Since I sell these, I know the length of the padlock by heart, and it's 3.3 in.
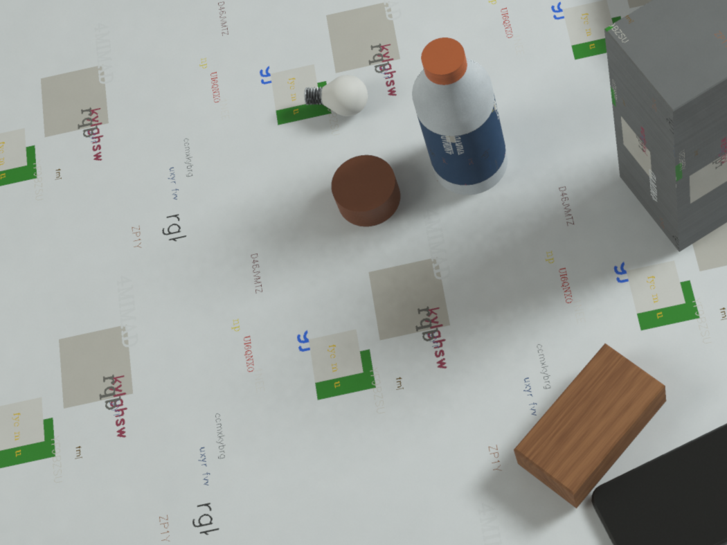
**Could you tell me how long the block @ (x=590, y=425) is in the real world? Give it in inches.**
4 in

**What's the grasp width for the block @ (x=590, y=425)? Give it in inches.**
2.2 in

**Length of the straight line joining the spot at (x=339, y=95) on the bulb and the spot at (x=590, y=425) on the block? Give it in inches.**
13 in

